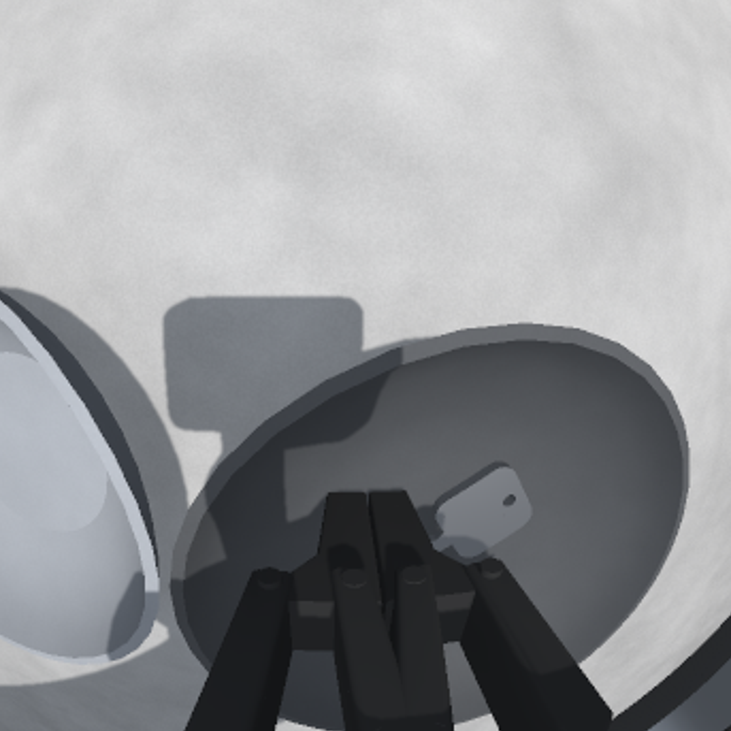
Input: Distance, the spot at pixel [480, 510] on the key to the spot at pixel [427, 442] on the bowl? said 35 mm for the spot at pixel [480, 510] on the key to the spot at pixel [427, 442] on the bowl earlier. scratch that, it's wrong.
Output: Estimated: 27 mm.
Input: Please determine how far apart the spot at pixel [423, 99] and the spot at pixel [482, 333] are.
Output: 63 mm or so.
